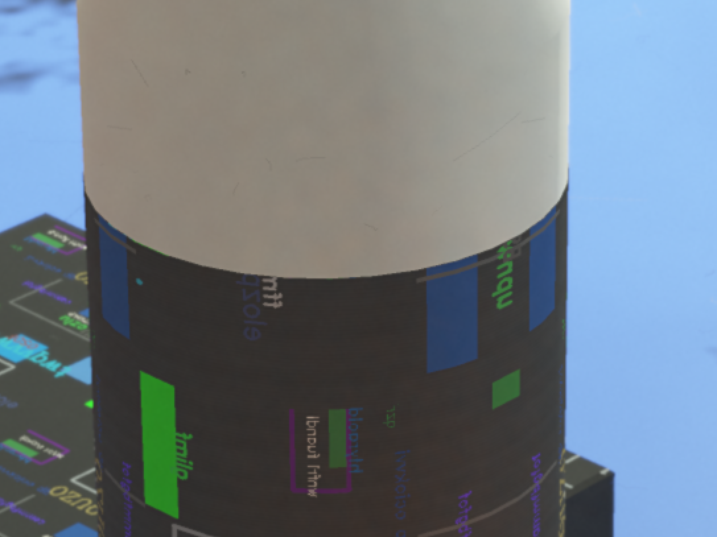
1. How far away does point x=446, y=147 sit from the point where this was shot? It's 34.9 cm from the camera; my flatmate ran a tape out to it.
34.9 cm
